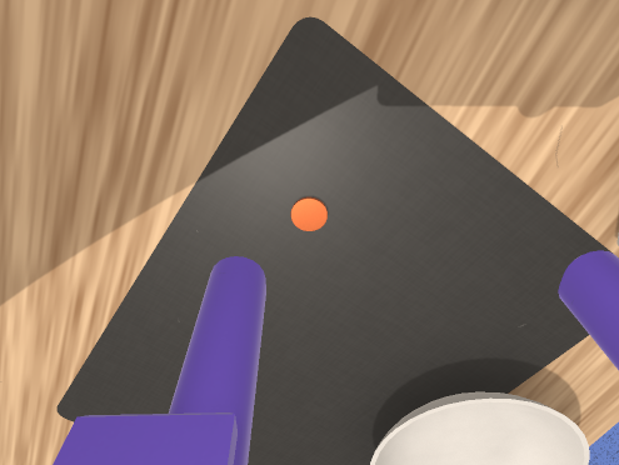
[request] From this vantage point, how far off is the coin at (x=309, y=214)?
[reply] ~20.7 cm
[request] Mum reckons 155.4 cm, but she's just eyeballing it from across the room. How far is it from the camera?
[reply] ~20.7 cm
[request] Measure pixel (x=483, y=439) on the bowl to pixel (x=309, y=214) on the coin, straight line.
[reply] ~20.1 cm
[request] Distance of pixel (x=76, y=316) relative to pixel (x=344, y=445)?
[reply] ~19.4 cm
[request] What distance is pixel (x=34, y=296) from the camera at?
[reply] ~24 cm
